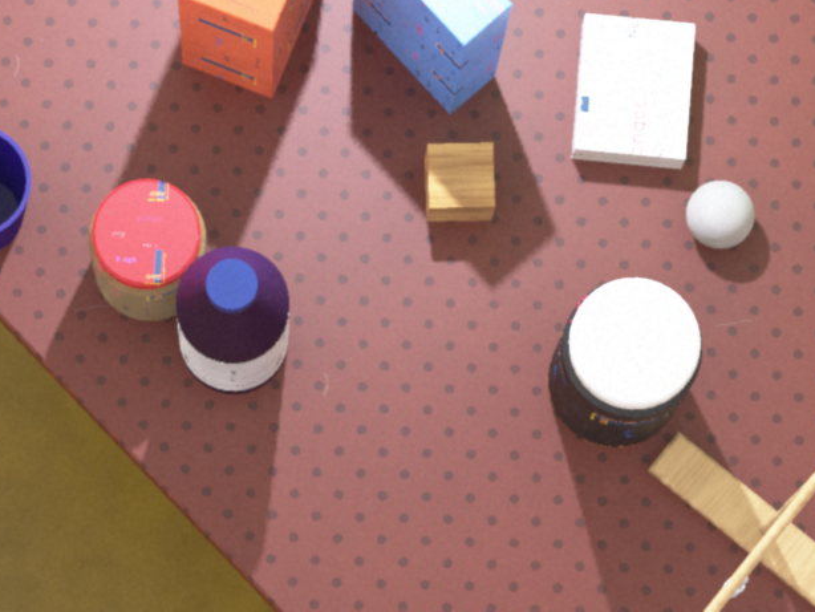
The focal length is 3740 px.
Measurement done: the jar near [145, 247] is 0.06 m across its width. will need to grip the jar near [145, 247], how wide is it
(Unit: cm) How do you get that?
Physical size ≈ 6.0 cm (from the question)
No estimate is needed, so the answer is 6.0 cm.
